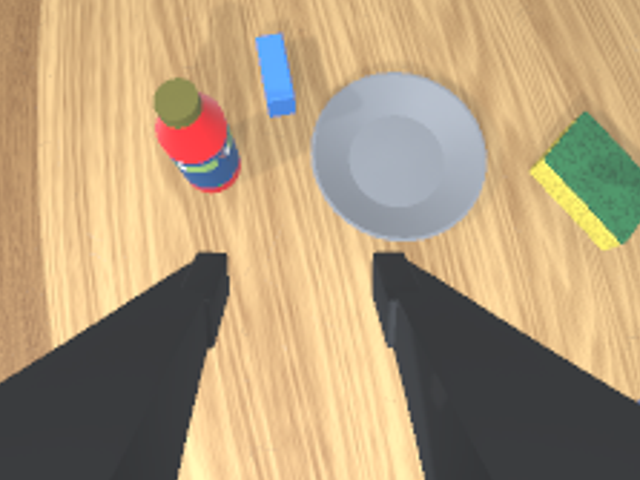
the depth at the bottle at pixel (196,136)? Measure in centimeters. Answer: about 33 cm
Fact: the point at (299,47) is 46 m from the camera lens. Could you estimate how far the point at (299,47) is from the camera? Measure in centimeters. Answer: 46 m can't be right. It looks like about 46 cm.
